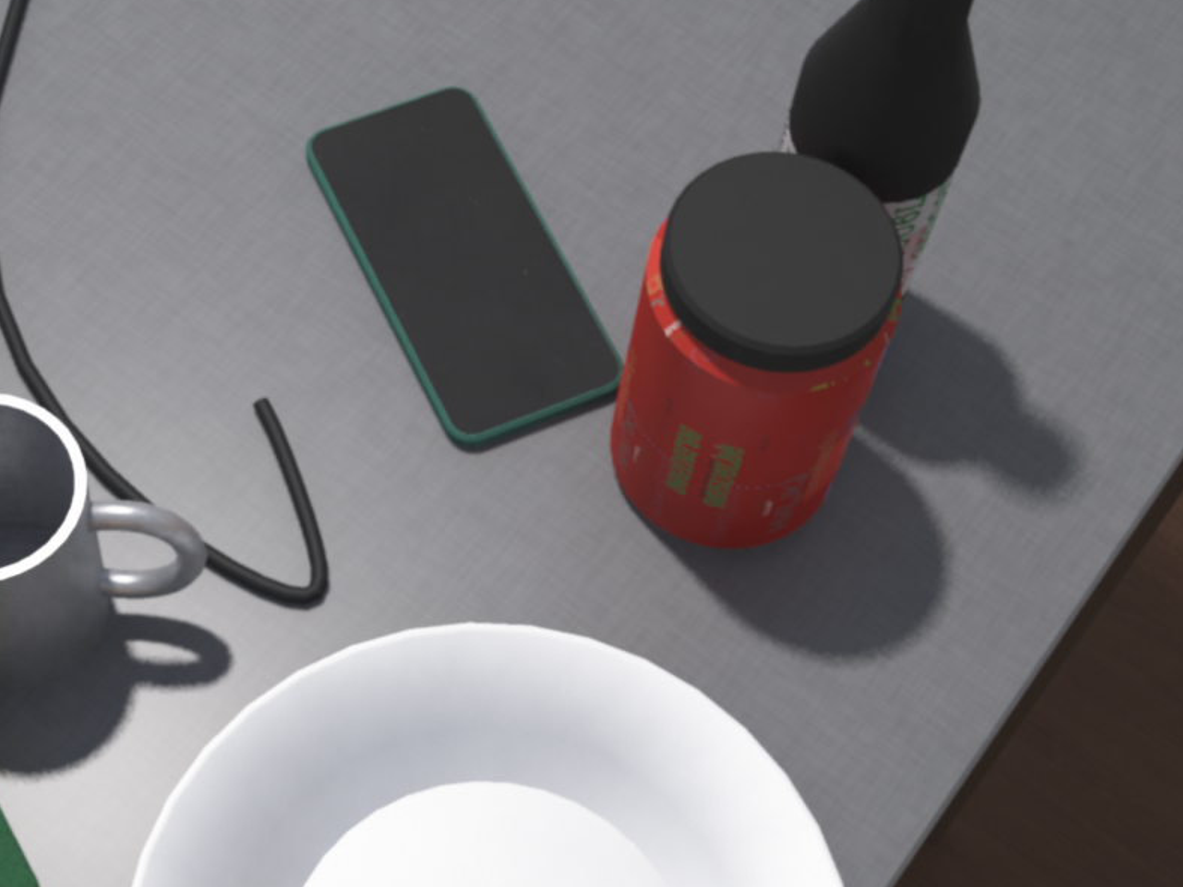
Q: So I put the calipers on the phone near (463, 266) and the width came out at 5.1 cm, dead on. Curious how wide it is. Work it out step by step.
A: Actual size = 5.1 cm (as stated)
So the width is 5.1 cm.
